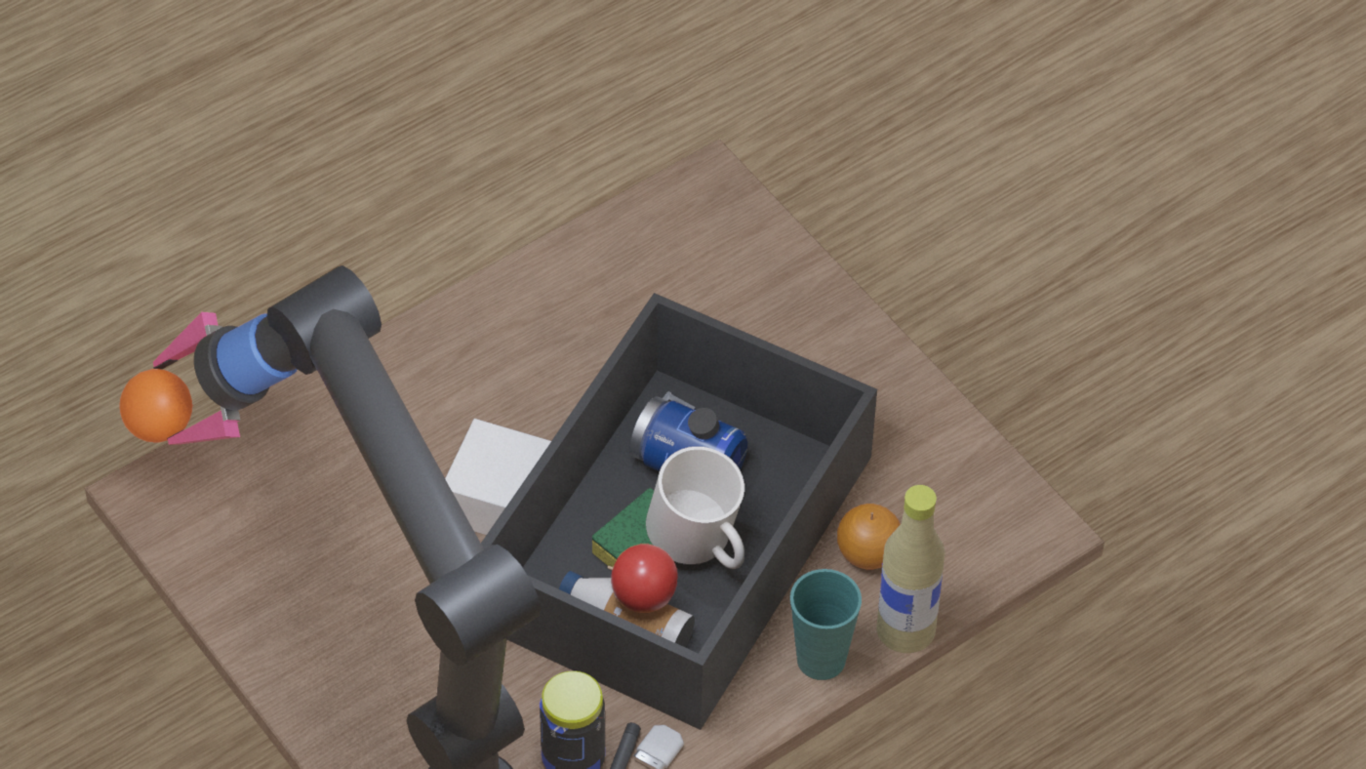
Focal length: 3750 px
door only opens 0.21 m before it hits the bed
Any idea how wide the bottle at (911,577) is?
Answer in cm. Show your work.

Distance from the camera: about 367.5 cm
Endpoints: (883, 565), (941, 572)
Apparent size = sqrt((941 - 883)^2 + (572 - 565)^2) = 58 px
True size = distance from the camera * apparent size / focal length = 367.5 * 58 / 3750 = 5.7 cm
